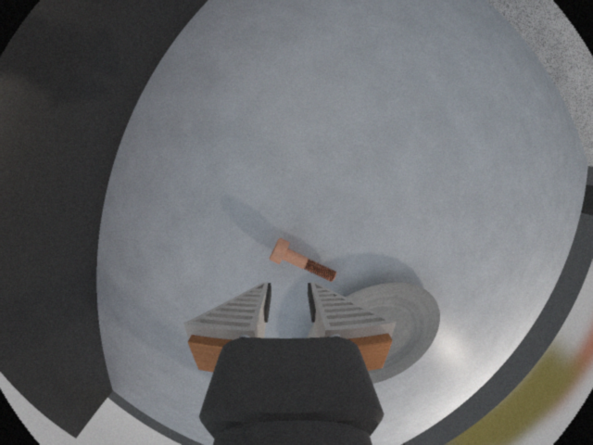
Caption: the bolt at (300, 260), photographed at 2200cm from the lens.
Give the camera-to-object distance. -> It looks closer to 25.1cm, so I'd double-check that 2200cm.
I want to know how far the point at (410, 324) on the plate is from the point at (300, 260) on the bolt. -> 22.3cm
